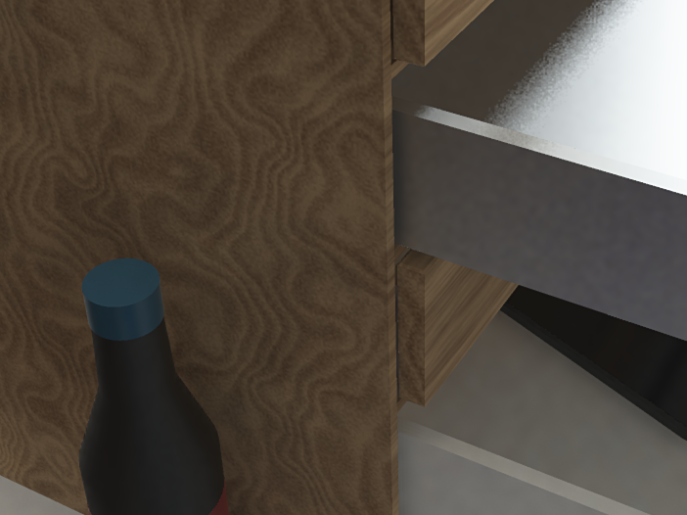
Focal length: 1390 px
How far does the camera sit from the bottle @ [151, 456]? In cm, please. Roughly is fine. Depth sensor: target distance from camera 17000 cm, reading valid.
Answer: That 17000 cm doesn't fit this picture. I'd estimate 57 cm.
